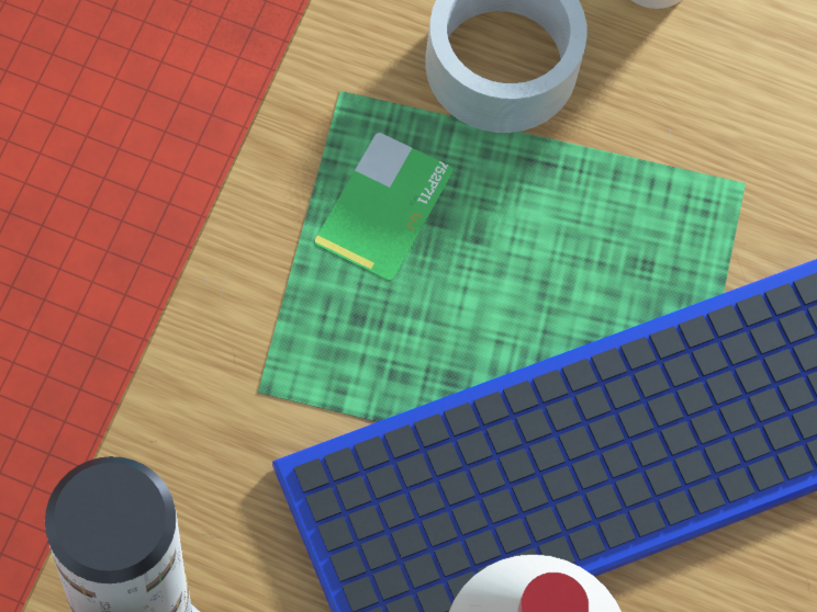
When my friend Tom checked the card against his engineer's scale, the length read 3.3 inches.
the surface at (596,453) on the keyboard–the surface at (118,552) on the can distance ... 19.7 inches
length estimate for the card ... 3.3 inches
